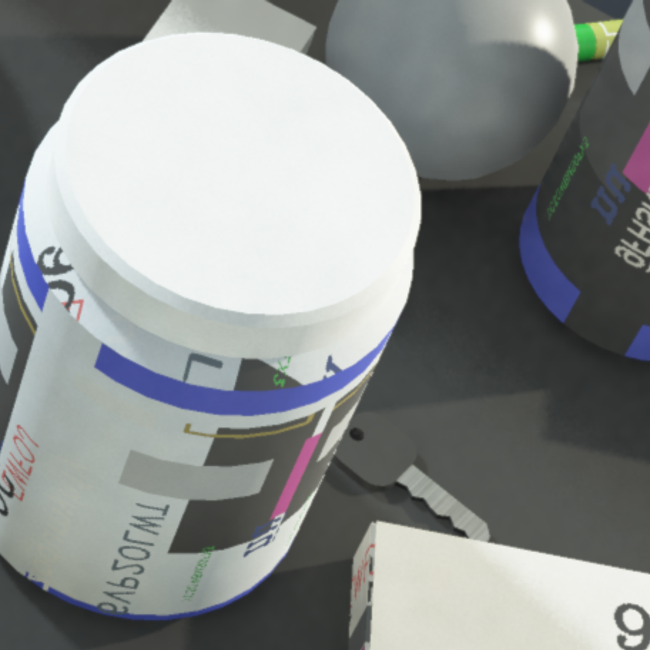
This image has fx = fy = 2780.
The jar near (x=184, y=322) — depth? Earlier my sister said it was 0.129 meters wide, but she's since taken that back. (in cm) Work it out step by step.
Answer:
Physical size ≈ 8.3 cm
Edge pixels: (9, 245), (353, 407)
Size in pixels = √((353 − 9)² + (407 − 245)²) = 380 px
Distance from the camera = focal length × physical size ÷ size in pixels = 2780 × 8.3 ÷ 380 = 60.7 cm
